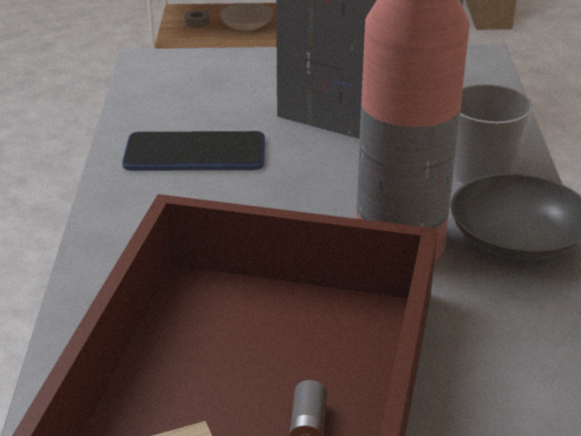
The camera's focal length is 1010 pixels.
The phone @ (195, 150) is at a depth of 113.6 cm.
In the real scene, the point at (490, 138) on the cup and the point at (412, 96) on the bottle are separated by 20.3 cm, point to point.
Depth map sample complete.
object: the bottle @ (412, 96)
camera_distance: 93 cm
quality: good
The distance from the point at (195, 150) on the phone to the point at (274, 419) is 45.3 cm.
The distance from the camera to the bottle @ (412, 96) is 93 cm.
